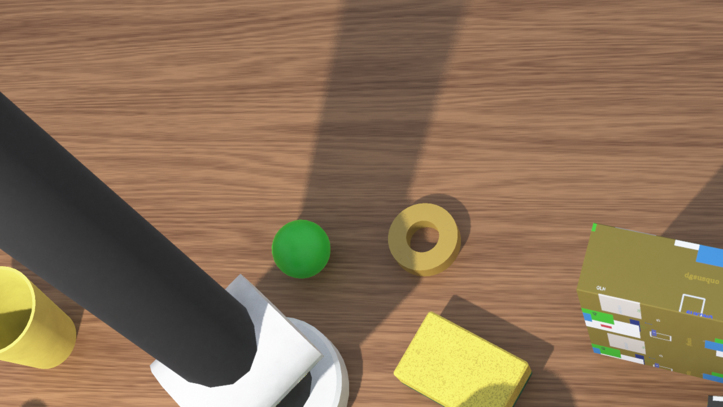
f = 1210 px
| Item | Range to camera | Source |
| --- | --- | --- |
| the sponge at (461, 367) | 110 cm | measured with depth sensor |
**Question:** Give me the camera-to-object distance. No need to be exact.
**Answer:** 110 cm.

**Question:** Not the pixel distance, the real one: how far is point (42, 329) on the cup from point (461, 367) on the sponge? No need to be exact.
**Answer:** 41 cm.

